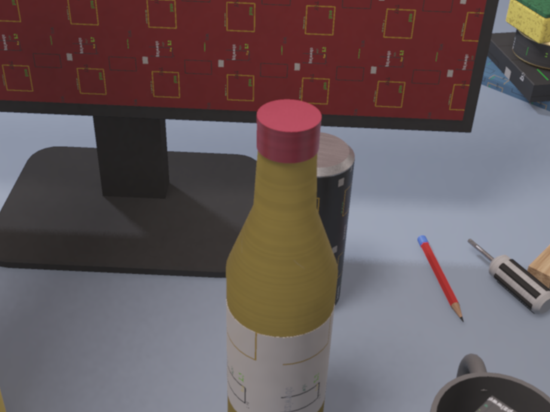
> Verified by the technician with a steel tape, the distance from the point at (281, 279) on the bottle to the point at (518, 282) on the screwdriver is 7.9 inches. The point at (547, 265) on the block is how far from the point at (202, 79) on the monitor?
8.9 inches
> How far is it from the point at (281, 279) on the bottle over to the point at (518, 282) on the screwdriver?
7.9 inches
